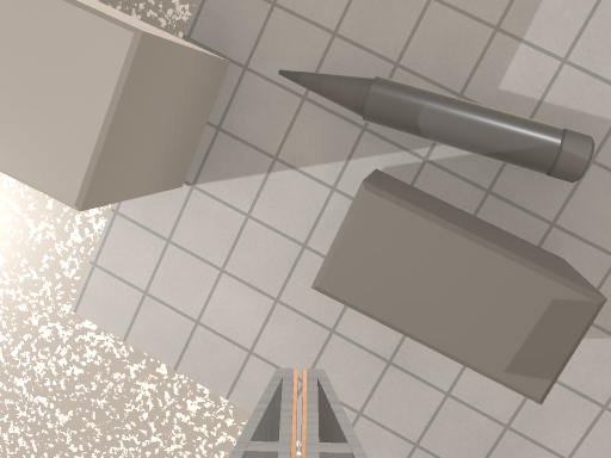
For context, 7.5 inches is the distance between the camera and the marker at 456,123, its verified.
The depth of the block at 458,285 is 6.4 inches.
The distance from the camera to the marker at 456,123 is 7.5 inches.
